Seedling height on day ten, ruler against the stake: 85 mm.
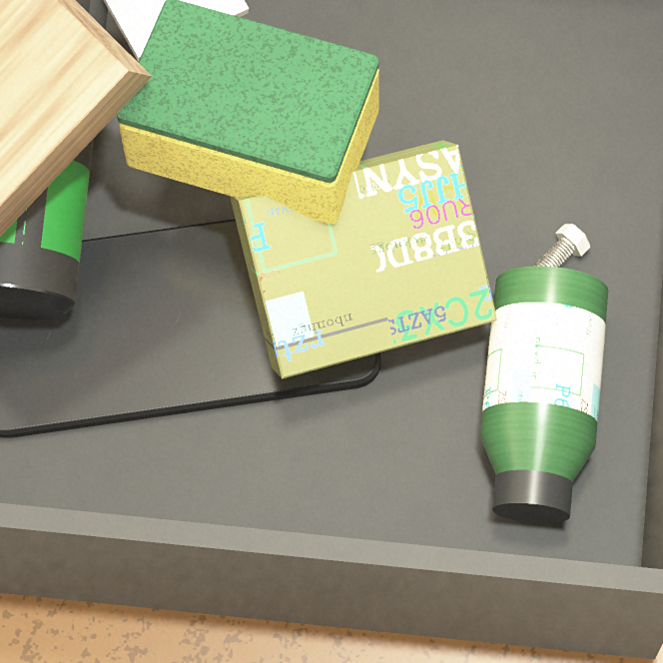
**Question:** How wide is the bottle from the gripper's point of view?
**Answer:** approx. 45 mm

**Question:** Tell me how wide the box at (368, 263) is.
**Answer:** approx. 89 mm

